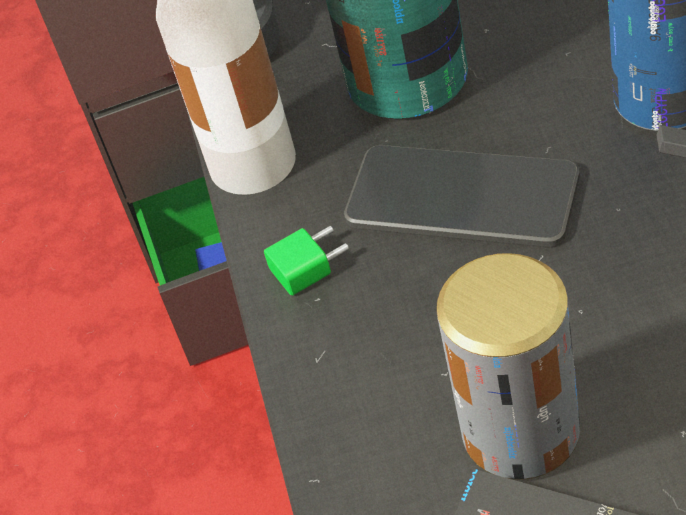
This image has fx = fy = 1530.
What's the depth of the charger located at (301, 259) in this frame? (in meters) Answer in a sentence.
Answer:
I'd say 0.945m.
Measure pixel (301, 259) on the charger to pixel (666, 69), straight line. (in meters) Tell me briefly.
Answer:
Approximately 0.254m.
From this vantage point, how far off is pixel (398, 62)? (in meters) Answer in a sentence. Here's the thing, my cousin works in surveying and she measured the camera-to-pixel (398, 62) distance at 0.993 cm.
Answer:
0.993 cm can't be right. It looks like about 0.993m.
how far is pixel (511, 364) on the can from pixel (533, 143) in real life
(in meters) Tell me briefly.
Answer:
0.282m
